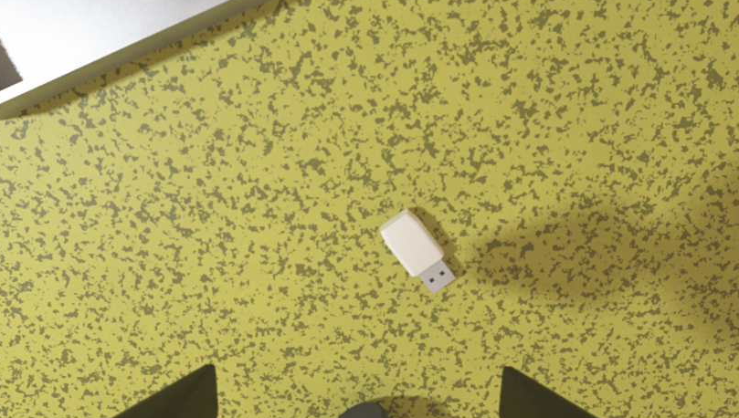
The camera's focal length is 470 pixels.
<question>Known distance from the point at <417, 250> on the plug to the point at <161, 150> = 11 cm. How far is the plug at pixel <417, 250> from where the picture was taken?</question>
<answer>around 19 cm</answer>
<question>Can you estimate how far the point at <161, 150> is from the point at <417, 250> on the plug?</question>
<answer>11 cm</answer>
